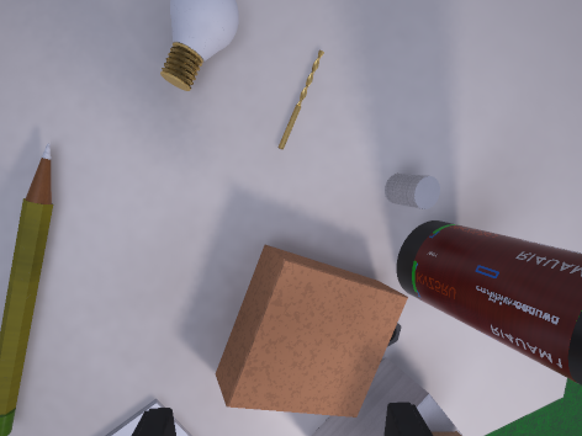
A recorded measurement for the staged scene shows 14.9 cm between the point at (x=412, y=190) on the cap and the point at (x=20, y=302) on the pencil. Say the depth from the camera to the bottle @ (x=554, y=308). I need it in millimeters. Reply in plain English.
It's 109 millimetres away.

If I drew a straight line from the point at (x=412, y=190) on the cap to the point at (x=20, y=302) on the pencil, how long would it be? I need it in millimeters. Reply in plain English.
I get 149 millimetres.

